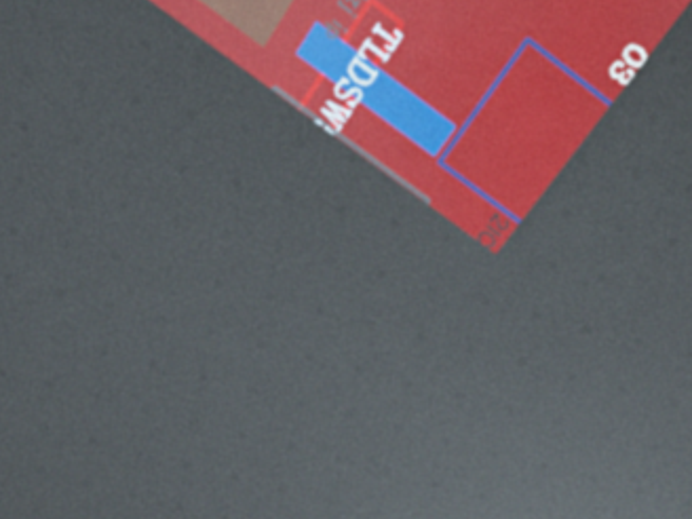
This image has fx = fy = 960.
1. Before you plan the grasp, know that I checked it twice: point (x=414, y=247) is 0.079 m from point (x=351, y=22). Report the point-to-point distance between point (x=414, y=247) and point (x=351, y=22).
0.079 m
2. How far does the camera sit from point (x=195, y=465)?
about 0.379 m
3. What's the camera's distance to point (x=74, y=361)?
about 0.377 m
